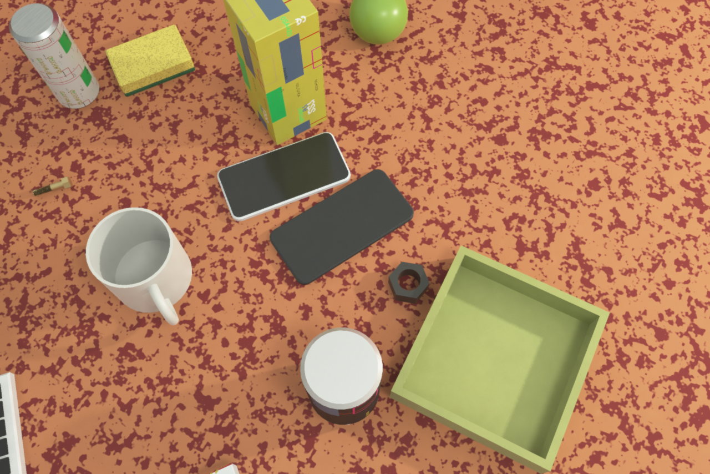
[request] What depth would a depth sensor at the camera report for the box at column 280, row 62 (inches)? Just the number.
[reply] 27.4
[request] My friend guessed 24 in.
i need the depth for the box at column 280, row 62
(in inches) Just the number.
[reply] 27.4
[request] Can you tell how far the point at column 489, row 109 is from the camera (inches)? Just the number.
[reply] 33.2
